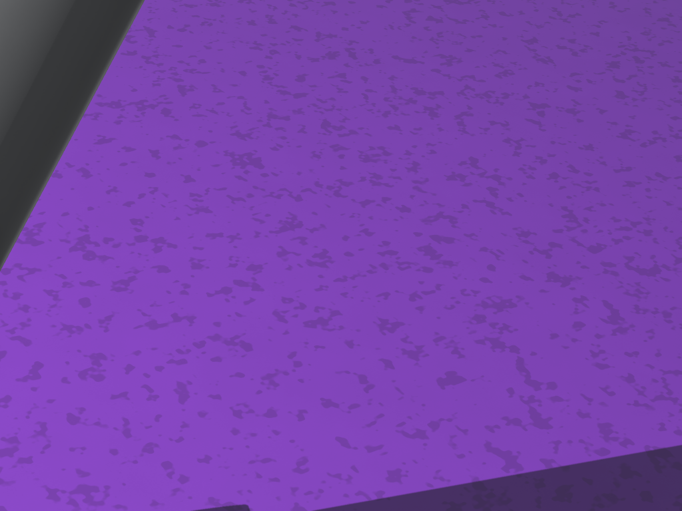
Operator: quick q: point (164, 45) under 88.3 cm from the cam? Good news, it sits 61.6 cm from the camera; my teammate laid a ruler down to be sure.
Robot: yes
